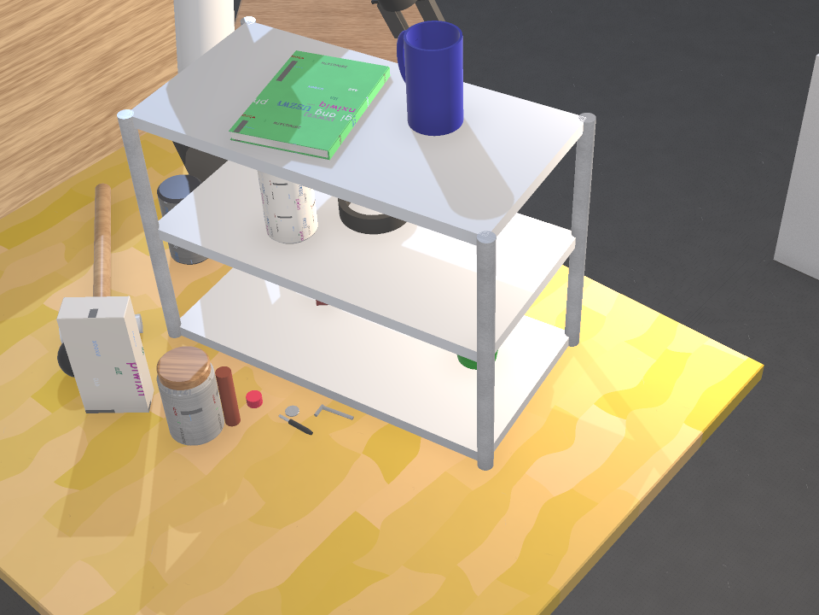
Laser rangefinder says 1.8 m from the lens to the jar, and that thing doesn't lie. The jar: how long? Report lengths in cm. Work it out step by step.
Distance from the camera = 180.0 cm, as given
Endpoints: (178, 348), (202, 443)
Apparent size = sqrt((202 - 178)^2 + (443 - 348)^2) = 98 px
Focal length ≈ 1240 px
Real size = distance from the camera * apparent size / focal length = 180.0 * 98 / 1240 = 14.2 cm
